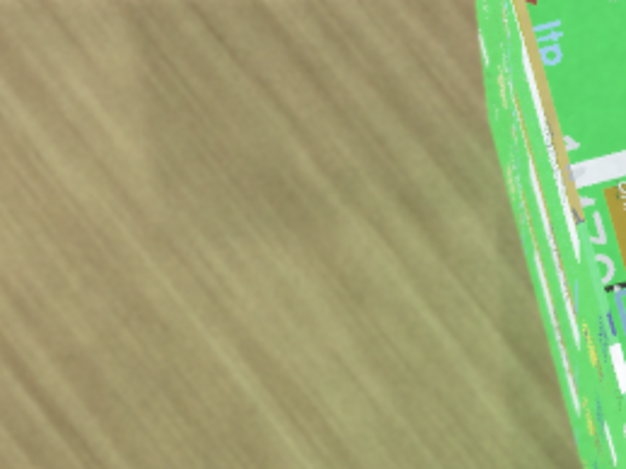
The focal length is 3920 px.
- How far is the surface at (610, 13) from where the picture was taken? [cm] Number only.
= 33.5
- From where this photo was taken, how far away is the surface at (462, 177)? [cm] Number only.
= 49.3
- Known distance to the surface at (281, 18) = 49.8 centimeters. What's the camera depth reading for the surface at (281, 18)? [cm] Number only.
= 49.8
